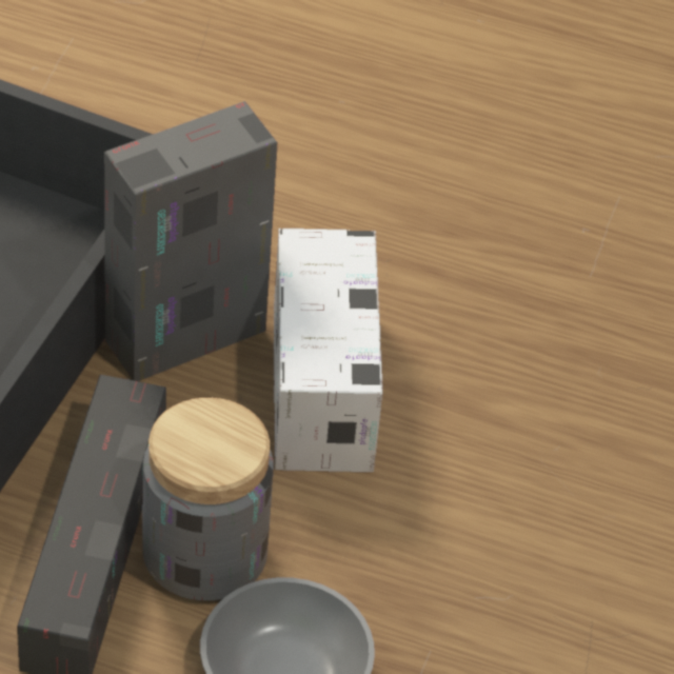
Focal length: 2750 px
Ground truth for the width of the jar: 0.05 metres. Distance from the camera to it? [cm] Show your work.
Real size = 5.0 cm (from the question)
Edge pixels: (144, 498), (271, 500)
Apparent size = sqrt((271 - 144)^2 + (500 - 498)^2) = 127 px
Depth = focal length * real size / apparent size = 2750 * 5.0 / 127 = 108.3 cm
